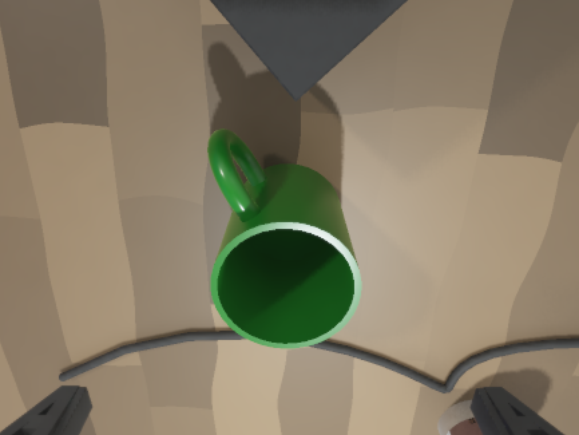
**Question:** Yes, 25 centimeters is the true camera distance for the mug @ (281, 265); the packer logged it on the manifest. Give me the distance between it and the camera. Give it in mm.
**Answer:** 250 millimetres

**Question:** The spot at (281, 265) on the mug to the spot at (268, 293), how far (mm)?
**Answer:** approx. 33 millimetres

